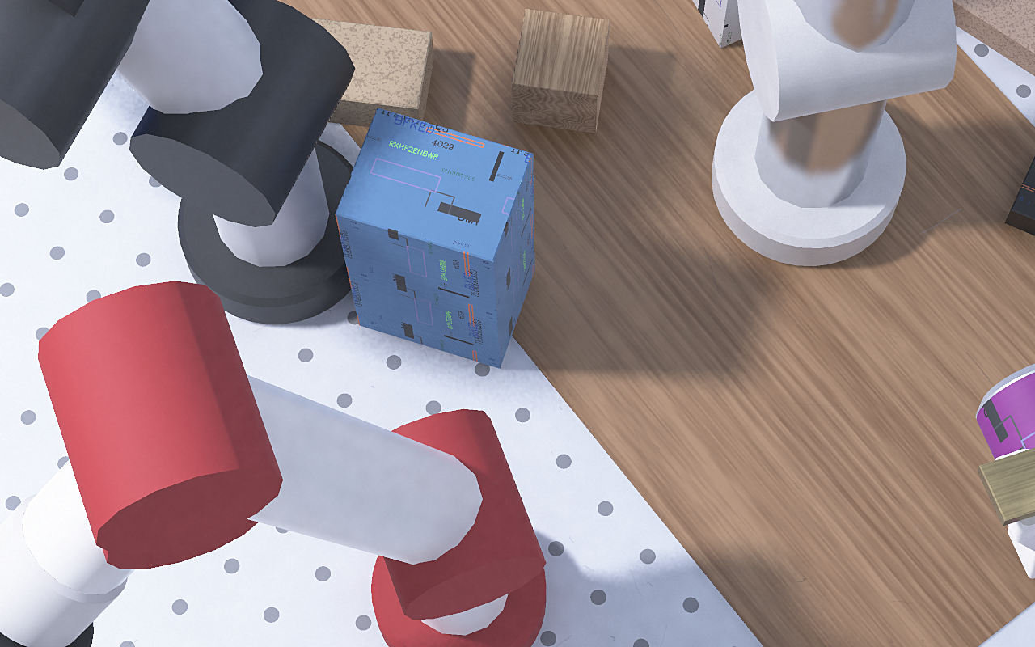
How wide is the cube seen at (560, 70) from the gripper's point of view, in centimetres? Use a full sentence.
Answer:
The width across the cube seen at (560, 70) works out to 5.3 centimetres.
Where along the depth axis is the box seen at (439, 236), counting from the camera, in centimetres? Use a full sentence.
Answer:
The camera sees the box seen at (439, 236) at a depth of 118.5 centimetres.
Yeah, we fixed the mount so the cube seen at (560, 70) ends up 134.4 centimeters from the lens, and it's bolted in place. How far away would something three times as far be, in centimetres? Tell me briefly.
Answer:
Going by the figure you gave, it's 403.2 centimetres.
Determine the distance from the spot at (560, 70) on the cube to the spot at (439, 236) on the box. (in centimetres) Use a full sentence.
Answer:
As the crow flies, the spot at (560, 70) on the cube to the spot at (439, 236) on the box is 20 centimetres.
